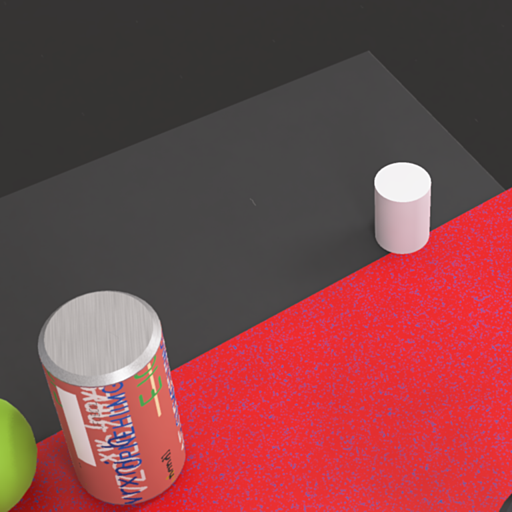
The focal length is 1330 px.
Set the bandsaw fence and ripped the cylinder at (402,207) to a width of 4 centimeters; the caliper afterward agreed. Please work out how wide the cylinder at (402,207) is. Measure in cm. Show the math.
True size ≈ 4.0 cm, as given
No estimate is needed, so the answer is 4.0 cm.
